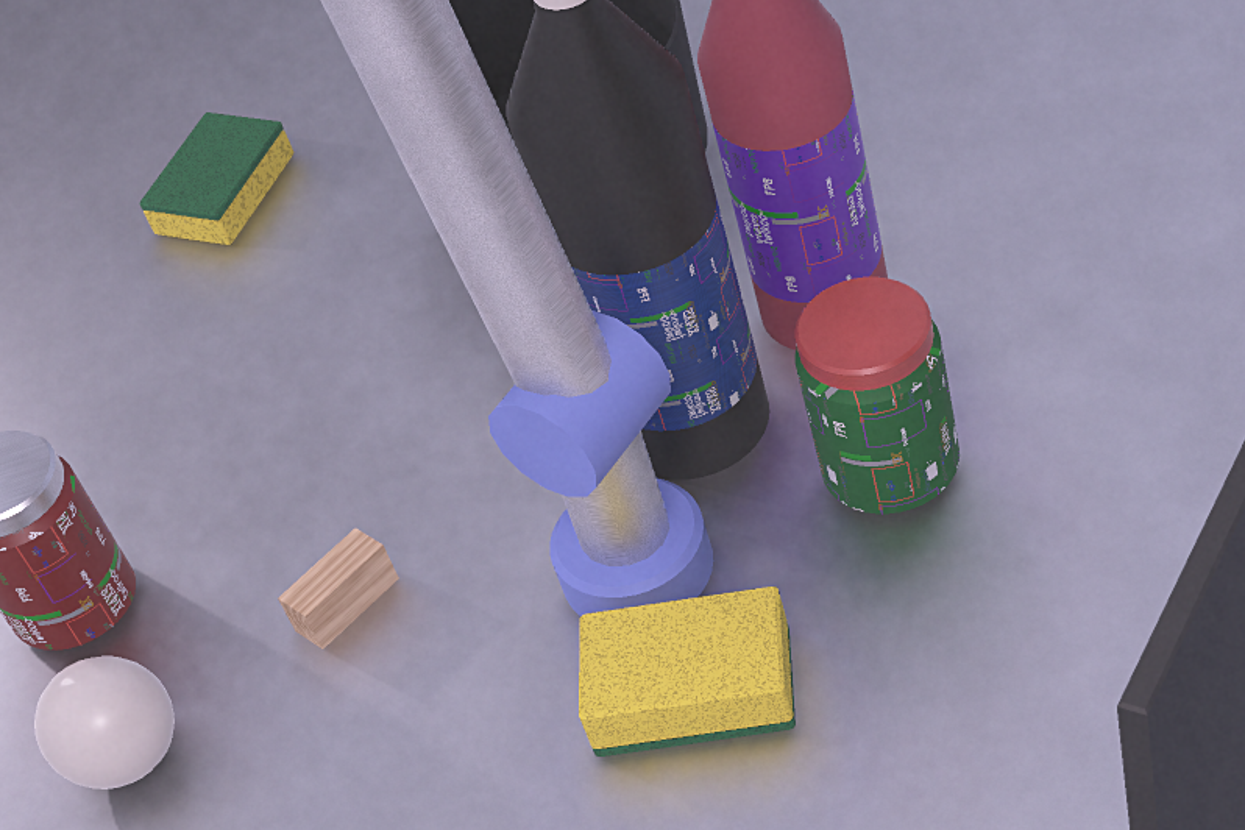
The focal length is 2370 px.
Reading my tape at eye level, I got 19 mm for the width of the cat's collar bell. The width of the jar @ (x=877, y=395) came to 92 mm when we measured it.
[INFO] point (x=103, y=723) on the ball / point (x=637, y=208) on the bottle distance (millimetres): 460
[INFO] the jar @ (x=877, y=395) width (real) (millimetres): 92
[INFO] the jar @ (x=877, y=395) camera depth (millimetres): 1496
